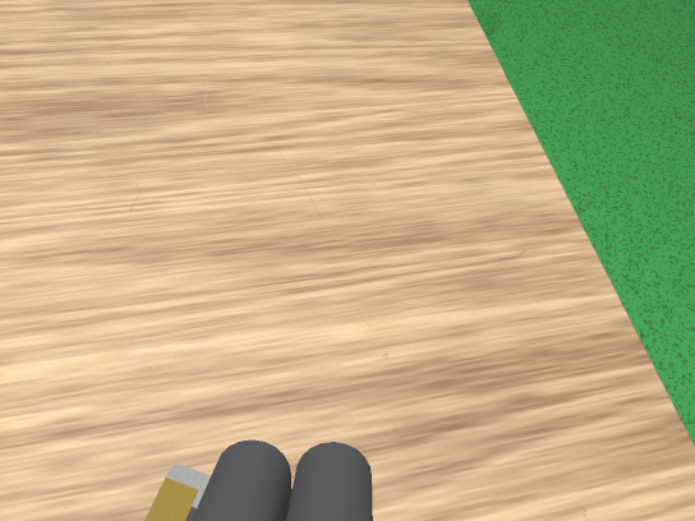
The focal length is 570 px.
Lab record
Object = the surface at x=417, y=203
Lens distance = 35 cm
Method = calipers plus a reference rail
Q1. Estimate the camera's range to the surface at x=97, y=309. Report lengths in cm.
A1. 29.2 cm.

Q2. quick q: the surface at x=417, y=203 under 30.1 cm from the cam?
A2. No.

